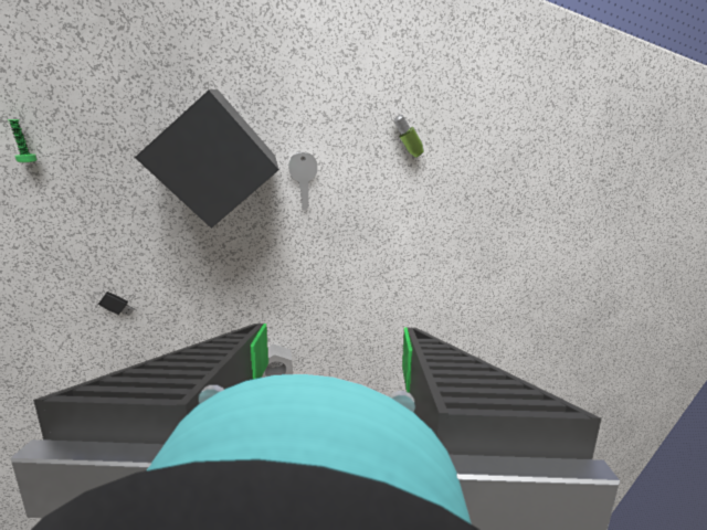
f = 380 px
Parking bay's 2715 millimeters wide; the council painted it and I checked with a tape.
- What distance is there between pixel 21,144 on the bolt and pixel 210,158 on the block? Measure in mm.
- 134 millimeters
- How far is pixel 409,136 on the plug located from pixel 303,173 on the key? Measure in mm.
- 89 millimeters
